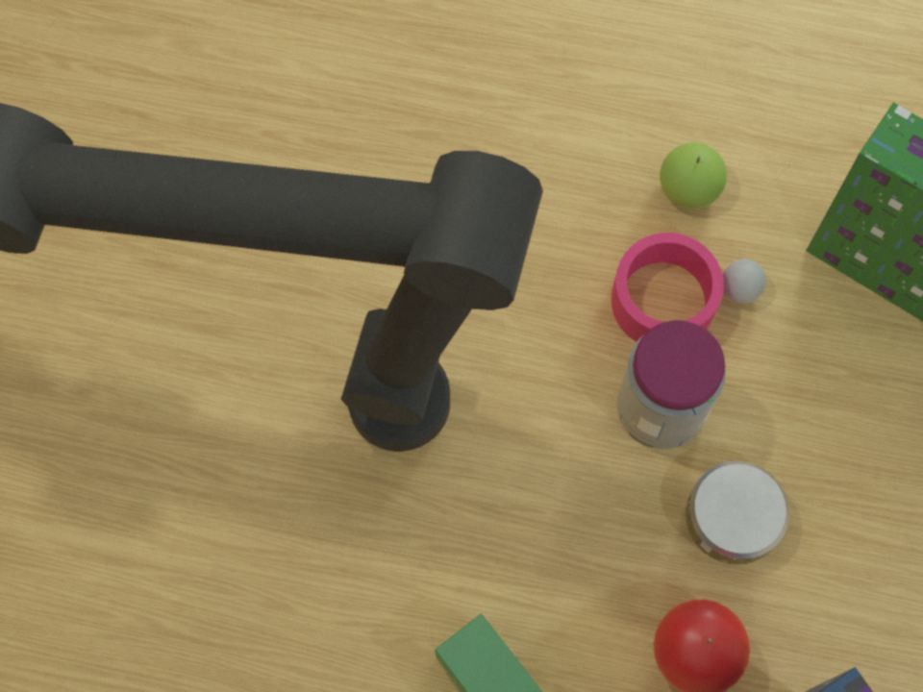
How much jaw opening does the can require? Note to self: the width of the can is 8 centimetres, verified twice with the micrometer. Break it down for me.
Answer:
Real size ≈ 8.0 cm (given)
So the width is 8.0 cm.
